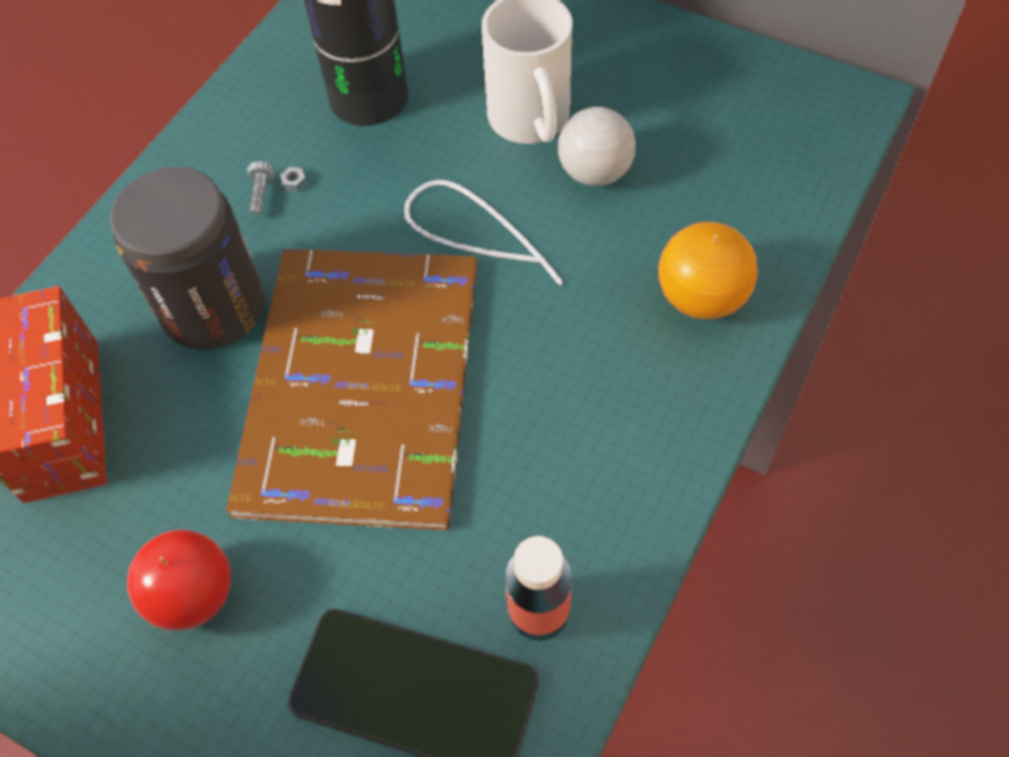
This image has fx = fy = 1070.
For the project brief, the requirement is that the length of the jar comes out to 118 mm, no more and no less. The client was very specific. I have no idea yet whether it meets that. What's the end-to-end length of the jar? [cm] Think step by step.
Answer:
Distance ~ 83.5 cm
Endpoints: (147, 174), (232, 343)
Span in pixels = sqrt((232 - 147)**2 + (343 - 174)**2) = 189 px
True span = distance * span in pixels / focal length = 83.5 * 189 / 1070 = 14.7 cm
